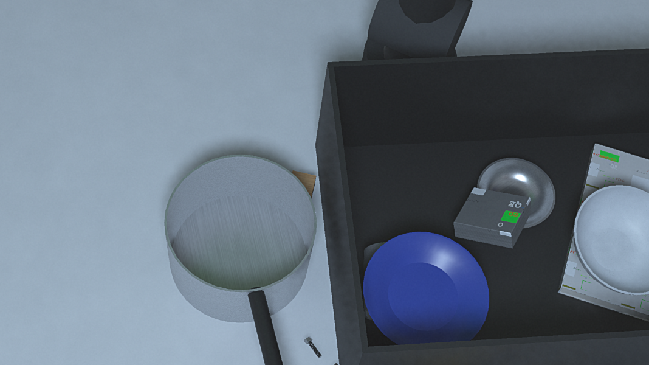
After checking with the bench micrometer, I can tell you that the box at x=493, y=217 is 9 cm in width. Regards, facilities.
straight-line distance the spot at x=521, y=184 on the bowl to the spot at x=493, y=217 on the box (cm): 14
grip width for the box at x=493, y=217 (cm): 9
